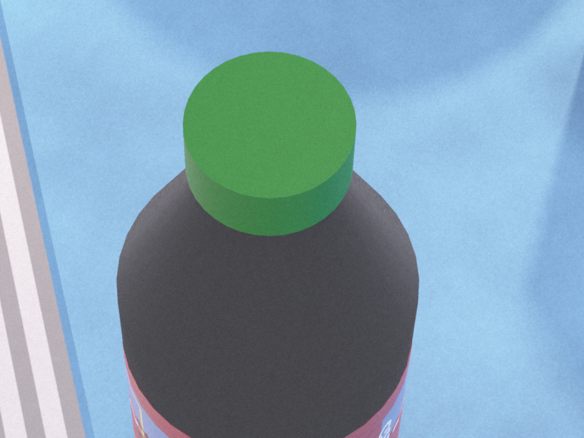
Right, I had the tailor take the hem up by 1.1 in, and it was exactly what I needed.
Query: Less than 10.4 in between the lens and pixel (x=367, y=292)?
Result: no
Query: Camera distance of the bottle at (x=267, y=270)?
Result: roughly 14.1 in
